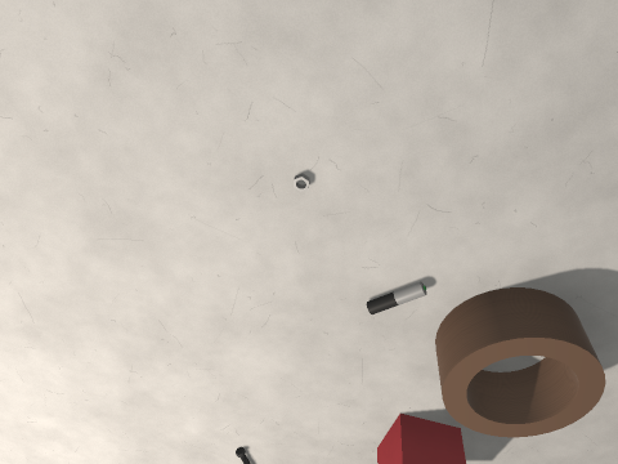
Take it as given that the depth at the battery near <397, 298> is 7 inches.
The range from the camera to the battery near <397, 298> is 7 inches.
